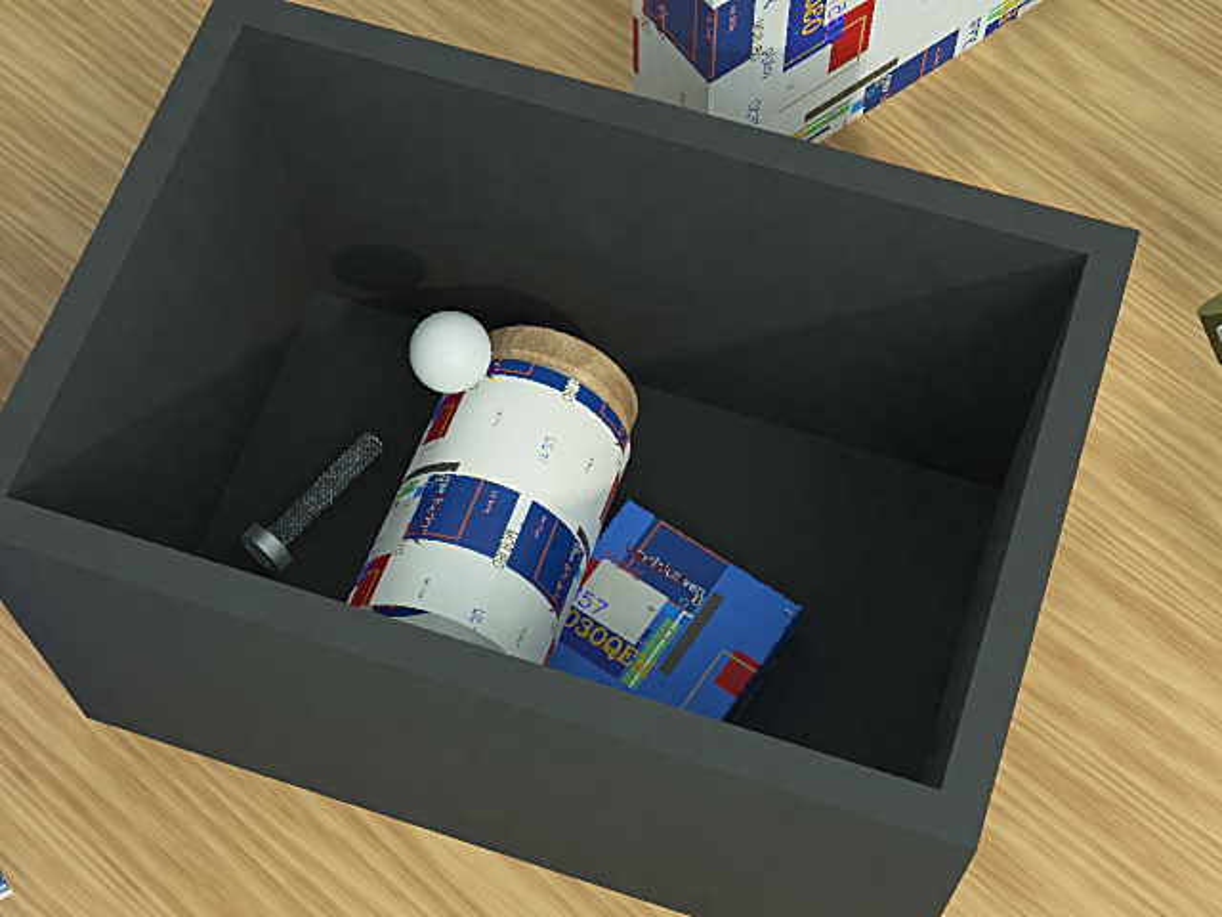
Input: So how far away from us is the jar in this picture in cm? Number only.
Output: 68.3
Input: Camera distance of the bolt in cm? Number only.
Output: 76.2
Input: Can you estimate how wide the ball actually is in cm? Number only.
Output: 2.7
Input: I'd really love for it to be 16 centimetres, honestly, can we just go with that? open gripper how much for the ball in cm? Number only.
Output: 2.7
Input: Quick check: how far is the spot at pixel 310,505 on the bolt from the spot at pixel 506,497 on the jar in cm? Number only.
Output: 11
